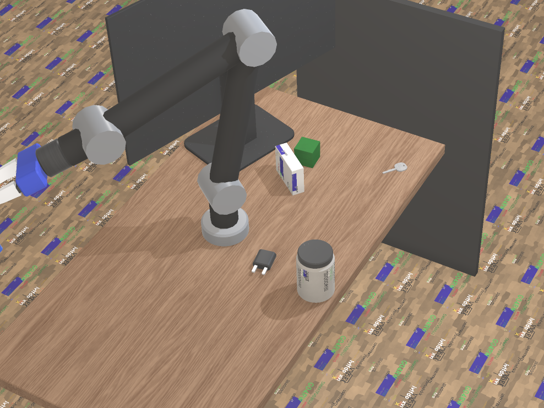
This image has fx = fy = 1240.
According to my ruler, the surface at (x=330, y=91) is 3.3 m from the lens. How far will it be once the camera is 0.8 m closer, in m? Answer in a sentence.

That comes to 2.5 m.

